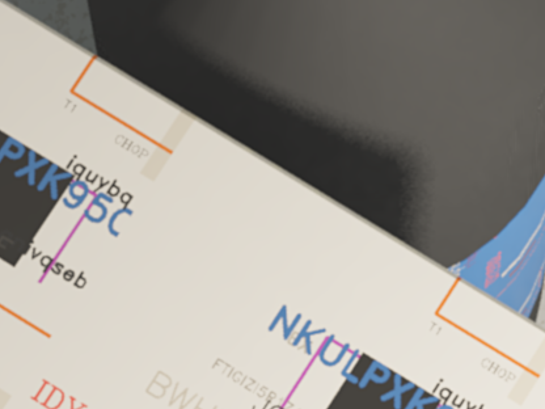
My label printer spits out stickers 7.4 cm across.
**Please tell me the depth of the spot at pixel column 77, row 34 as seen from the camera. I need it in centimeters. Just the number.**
108.7

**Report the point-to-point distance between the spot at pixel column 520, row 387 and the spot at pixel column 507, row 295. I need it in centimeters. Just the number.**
20.4

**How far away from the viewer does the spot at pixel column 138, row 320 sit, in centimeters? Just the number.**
77.4

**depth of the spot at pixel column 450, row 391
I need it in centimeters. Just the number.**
77

